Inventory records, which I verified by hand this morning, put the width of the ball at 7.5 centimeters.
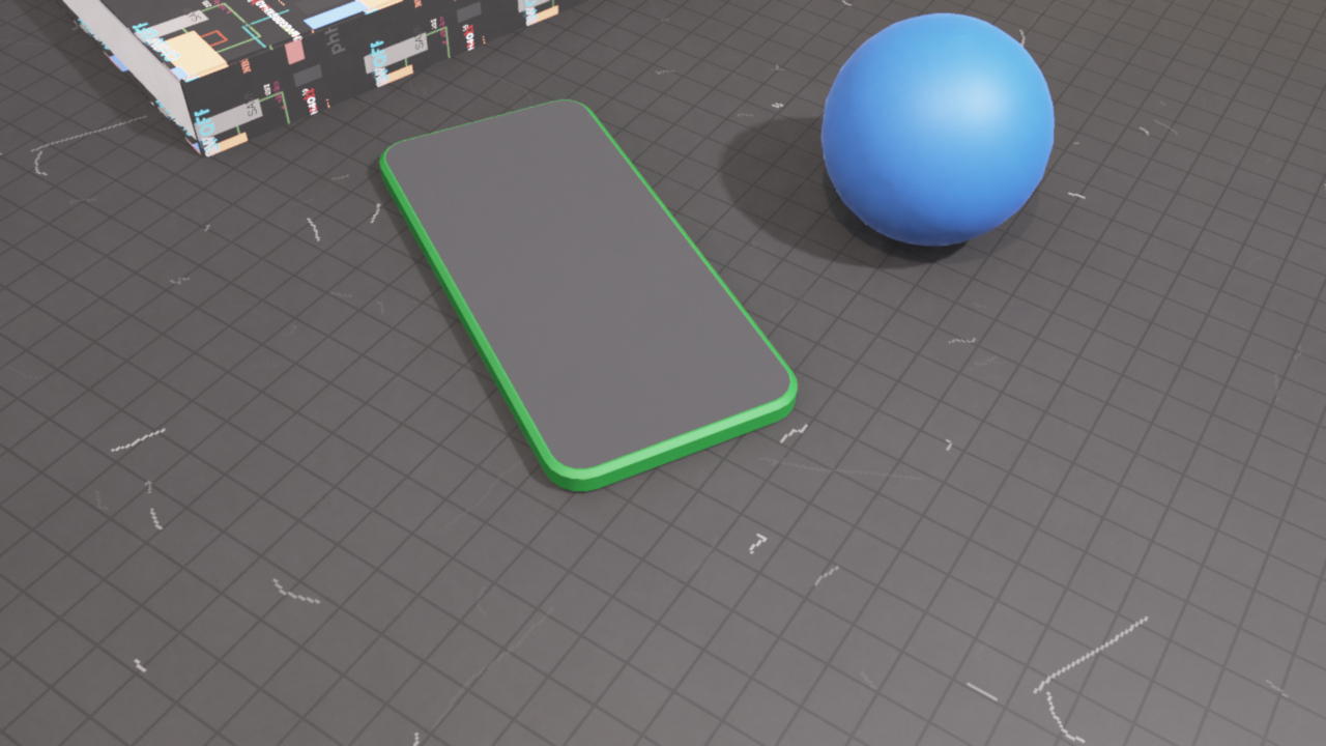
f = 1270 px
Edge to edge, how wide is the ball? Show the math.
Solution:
Actual span = 7.5 cm (your figure)
Answer: 7.5 cm
